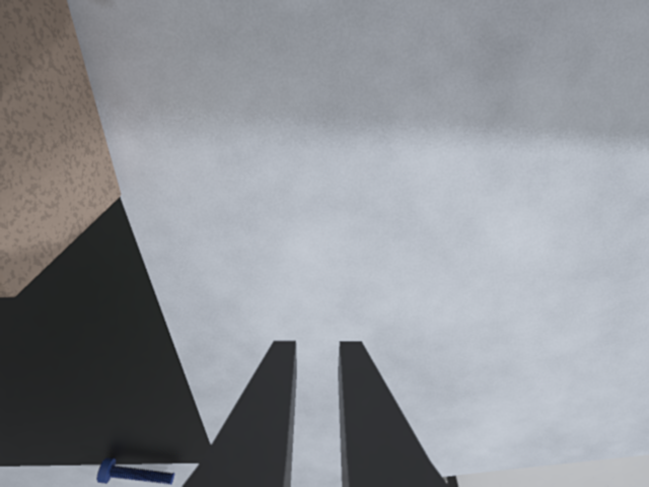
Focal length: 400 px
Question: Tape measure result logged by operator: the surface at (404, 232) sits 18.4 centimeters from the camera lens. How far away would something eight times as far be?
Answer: 147.2 centimeters

